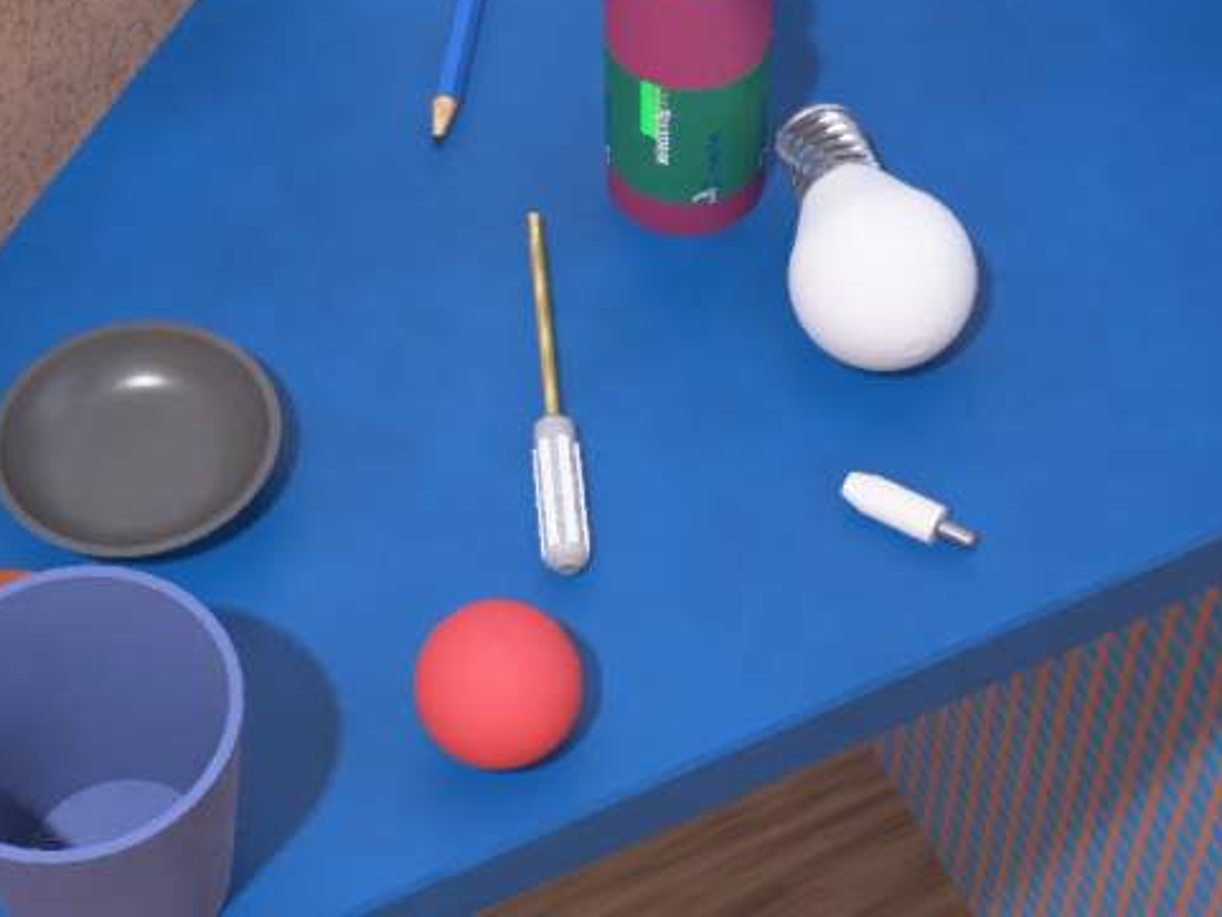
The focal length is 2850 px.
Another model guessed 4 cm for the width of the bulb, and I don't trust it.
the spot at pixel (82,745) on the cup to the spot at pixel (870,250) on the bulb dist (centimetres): 25
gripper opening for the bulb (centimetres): 5
